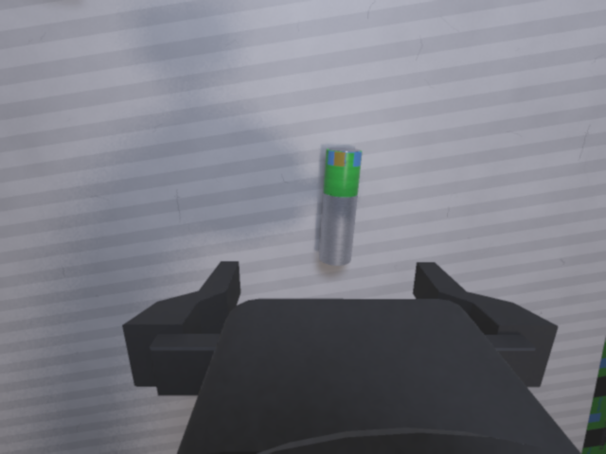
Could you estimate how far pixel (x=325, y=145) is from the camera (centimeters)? 20.2 cm
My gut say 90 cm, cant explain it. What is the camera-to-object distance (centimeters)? 20.2 cm
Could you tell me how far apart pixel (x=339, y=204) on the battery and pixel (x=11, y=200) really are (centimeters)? 20 cm
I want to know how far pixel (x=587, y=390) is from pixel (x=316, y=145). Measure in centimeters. 31 cm
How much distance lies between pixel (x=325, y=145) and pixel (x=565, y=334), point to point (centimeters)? 24.1 cm
